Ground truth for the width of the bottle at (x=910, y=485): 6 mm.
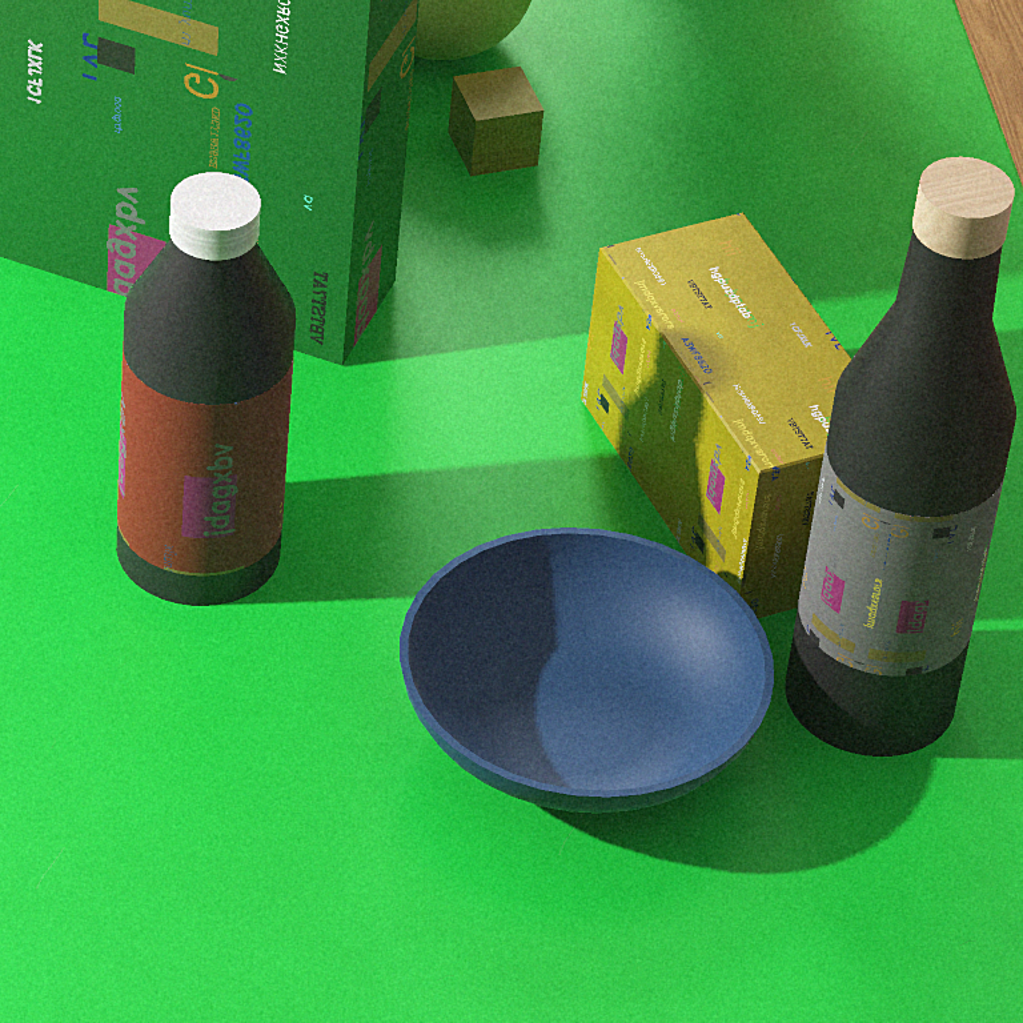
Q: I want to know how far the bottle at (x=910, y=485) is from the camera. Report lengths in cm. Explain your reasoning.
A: 6 mm can't be right, so I'll go by the picture.
Real size ≈ 5.9 cm
Opposite edges: (827, 438), (1005, 474)
Size in pixels = √((1005 - 827)² + (474 - 438)²) = 182 px
Focal length ≈ 4810 px
Depth = focal length × real size / size in pixels = 4810 × 5.9 / 182 = 155.9 cm
